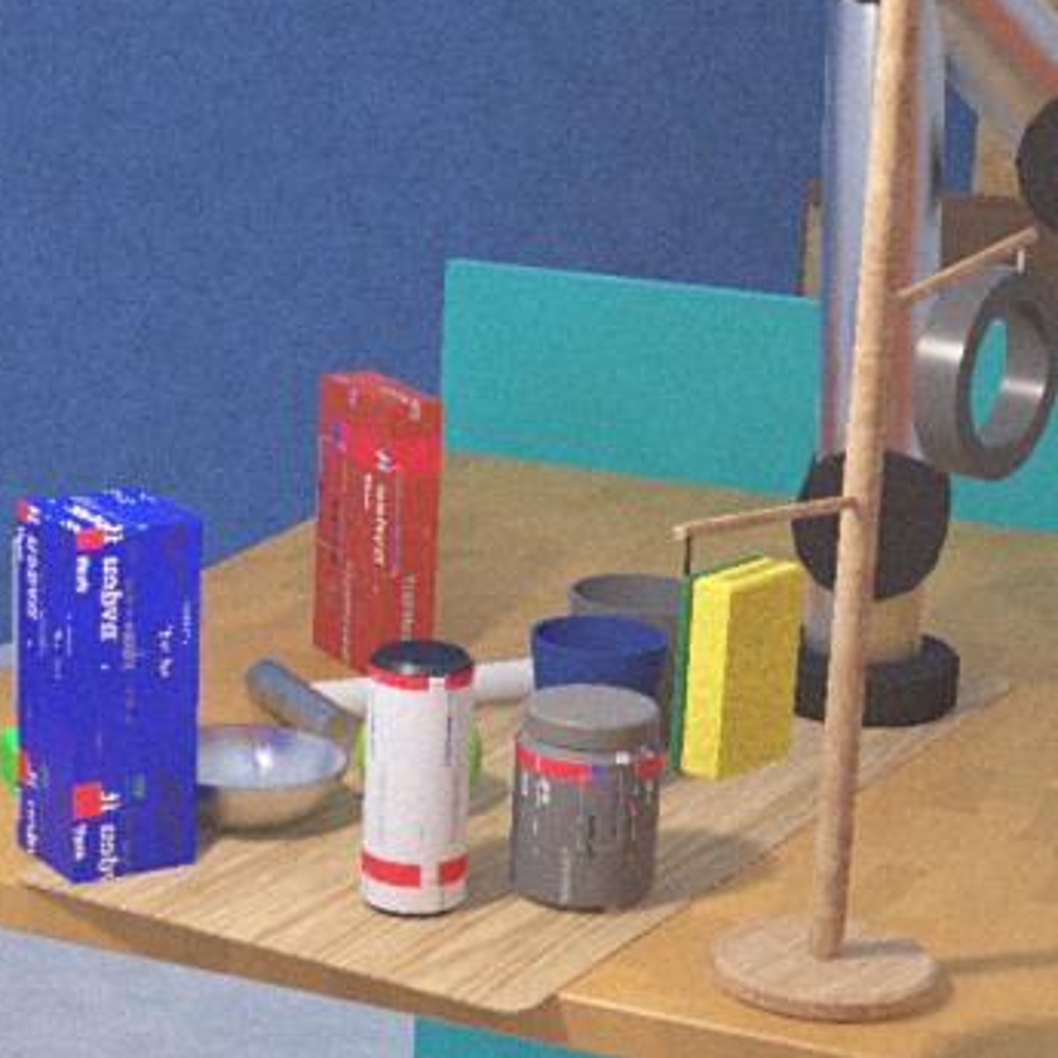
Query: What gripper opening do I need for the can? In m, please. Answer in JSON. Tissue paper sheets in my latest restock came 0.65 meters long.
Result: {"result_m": 0.05}
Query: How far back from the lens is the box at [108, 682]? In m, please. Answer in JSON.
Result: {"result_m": 1.61}
